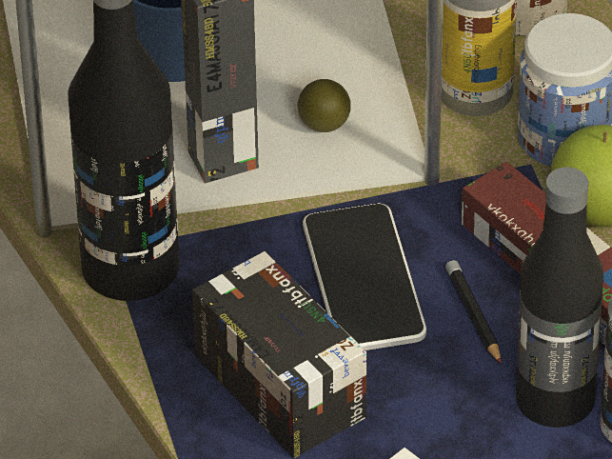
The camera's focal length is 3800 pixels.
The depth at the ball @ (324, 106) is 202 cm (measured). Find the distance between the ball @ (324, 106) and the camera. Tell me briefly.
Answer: Depth: 202 cm.
